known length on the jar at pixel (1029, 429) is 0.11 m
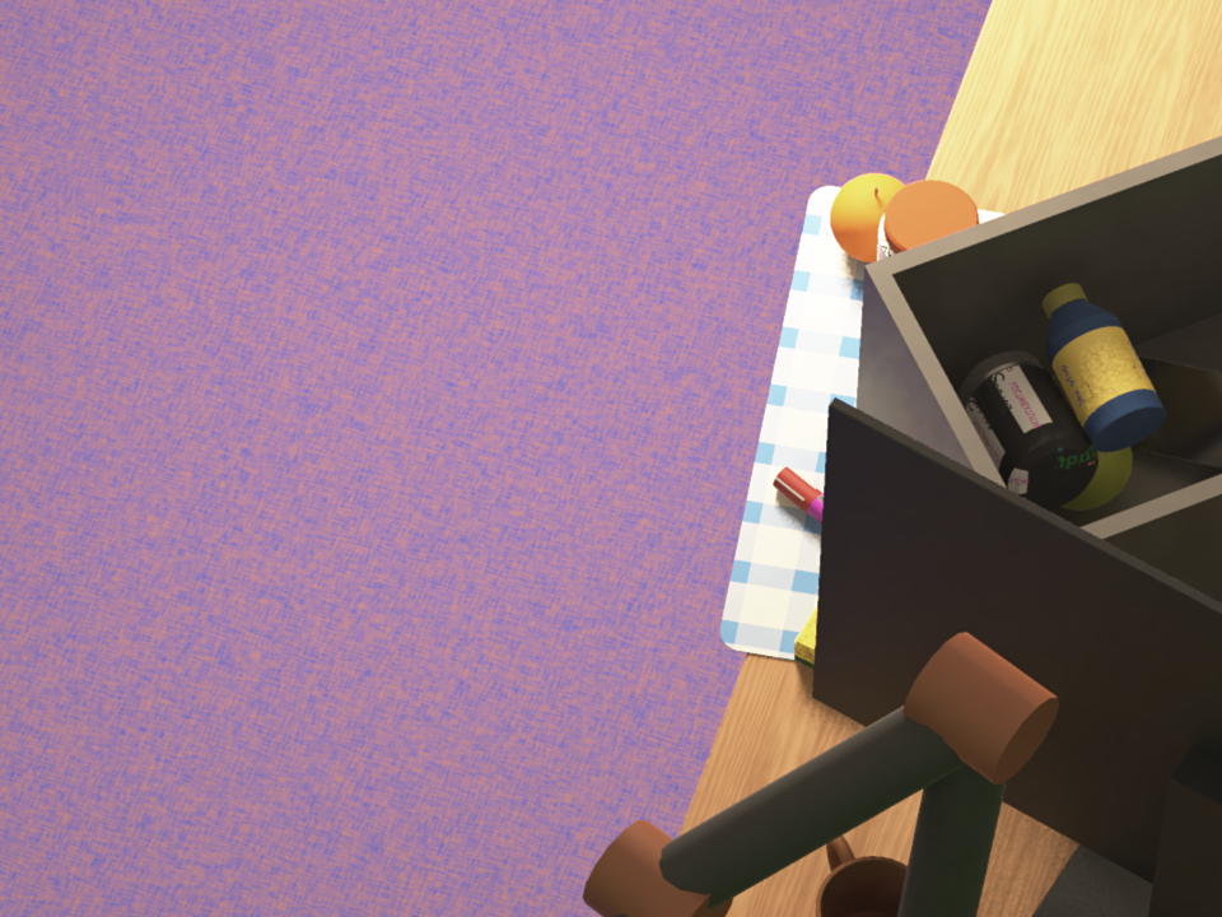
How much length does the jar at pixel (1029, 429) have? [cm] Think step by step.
True size = 11.0 cm (as stated)
So the length is 11.0 cm.
